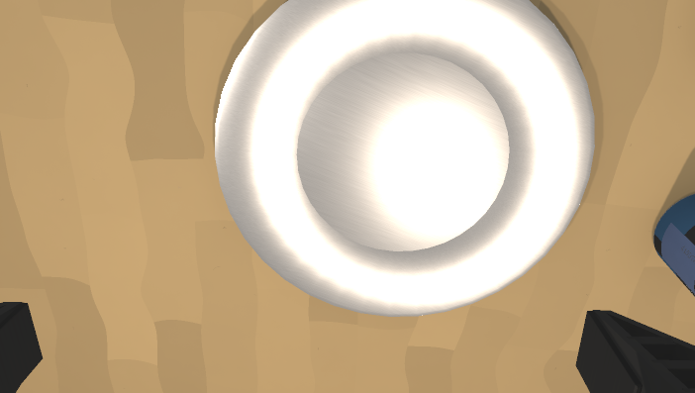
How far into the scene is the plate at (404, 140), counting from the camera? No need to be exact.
about 38 centimetres
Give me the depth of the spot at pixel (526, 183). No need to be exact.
about 38 centimetres
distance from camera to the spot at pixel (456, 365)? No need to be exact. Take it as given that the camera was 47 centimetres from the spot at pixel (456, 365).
47 centimetres
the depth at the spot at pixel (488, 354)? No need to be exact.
about 46 centimetres
